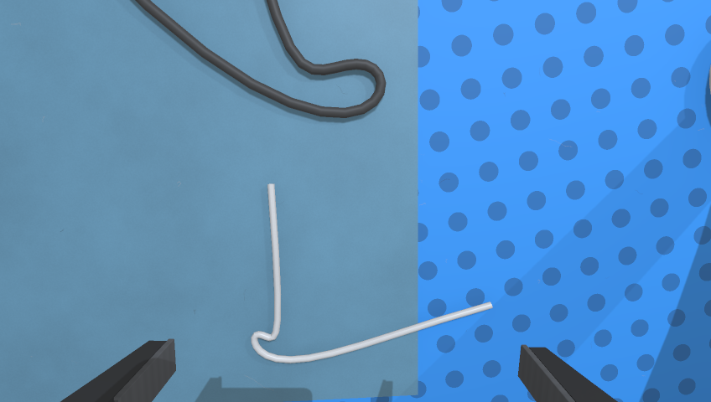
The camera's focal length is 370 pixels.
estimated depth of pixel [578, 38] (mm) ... 212
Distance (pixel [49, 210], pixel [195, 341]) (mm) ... 113
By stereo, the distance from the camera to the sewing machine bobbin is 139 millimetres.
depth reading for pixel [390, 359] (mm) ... 231
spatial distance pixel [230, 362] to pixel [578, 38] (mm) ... 284
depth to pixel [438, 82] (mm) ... 212
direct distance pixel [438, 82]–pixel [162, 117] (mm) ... 158
